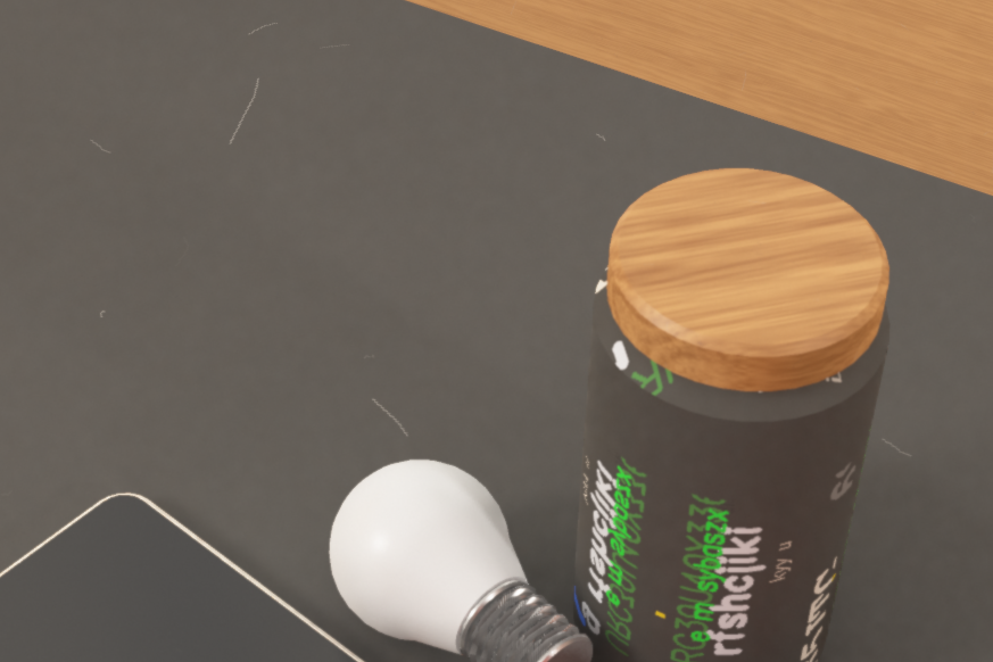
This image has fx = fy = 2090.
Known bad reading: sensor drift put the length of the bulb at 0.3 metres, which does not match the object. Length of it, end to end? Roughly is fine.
My estimate is 0.08 metres.
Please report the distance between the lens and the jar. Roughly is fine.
About 0.48 metres.
